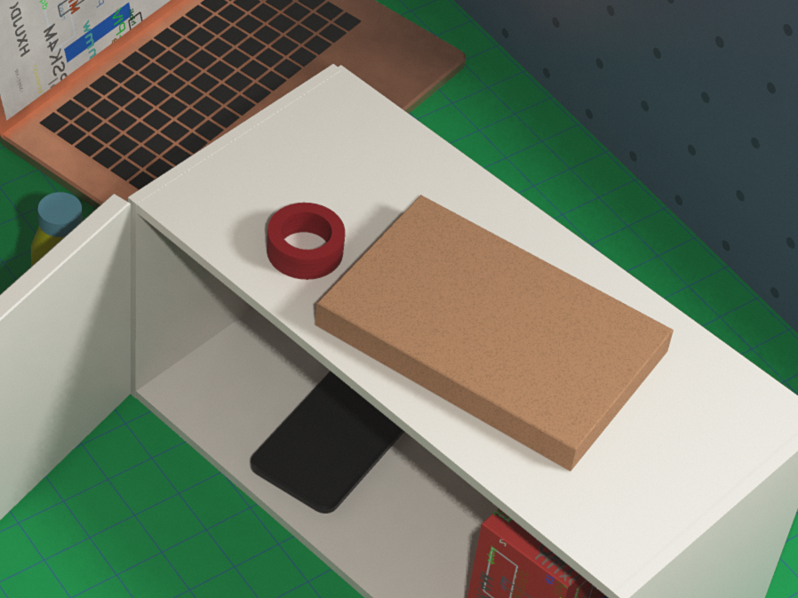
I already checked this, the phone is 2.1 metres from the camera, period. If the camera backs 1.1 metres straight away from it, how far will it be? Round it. It works out to 3.2 metres.
